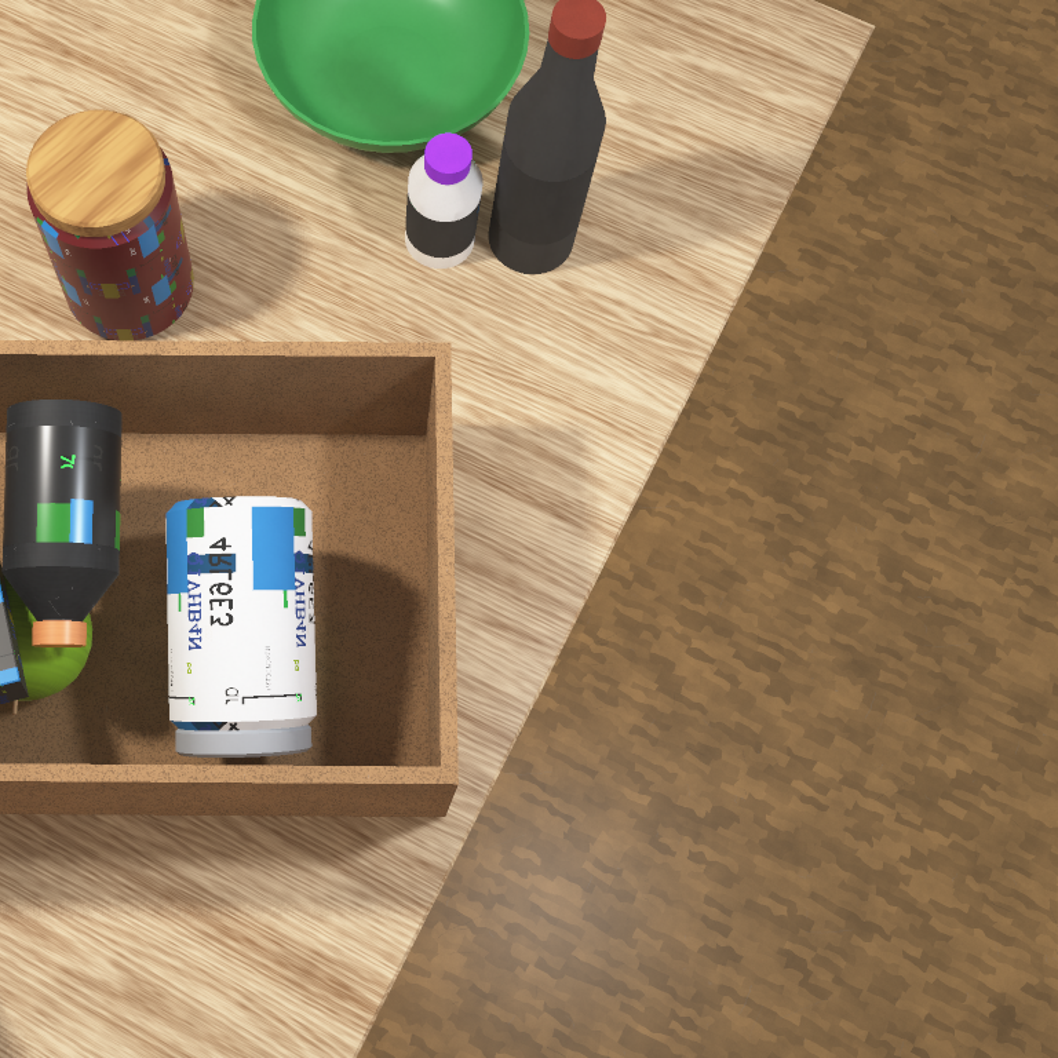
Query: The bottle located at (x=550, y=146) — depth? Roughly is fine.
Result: 86 centimeters
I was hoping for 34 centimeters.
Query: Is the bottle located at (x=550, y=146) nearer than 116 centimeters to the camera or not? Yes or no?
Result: yes
